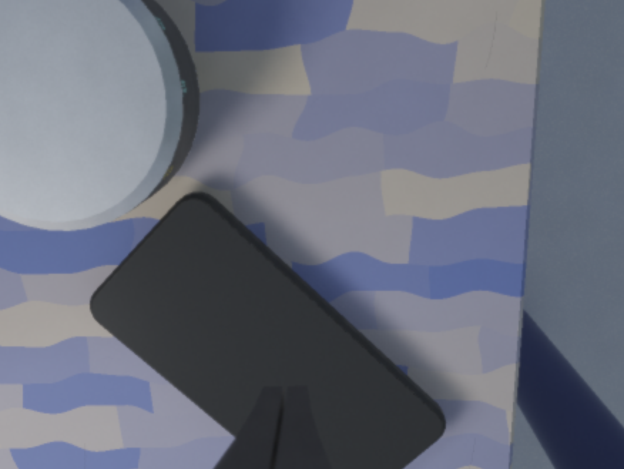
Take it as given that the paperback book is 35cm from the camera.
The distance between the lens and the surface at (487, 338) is 23.6cm.
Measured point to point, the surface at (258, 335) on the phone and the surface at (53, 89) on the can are 11.2cm apart.
